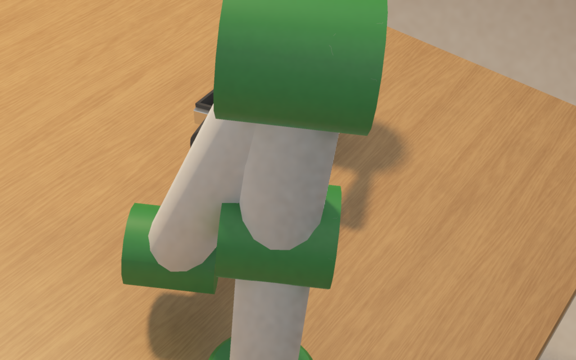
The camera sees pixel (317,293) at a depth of 744mm.
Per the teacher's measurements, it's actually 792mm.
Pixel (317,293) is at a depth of 792mm.
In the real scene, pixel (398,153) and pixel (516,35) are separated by 2040mm, point to point.
